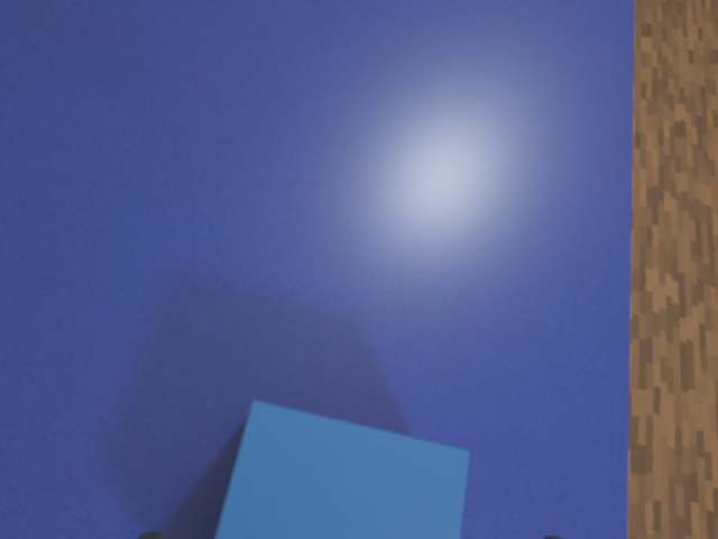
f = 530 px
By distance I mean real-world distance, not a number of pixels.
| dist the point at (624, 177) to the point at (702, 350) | 0.917 m |
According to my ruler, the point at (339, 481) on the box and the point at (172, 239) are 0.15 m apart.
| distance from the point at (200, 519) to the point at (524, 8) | 0.386 m |
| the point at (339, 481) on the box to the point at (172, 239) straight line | 0.15 m |
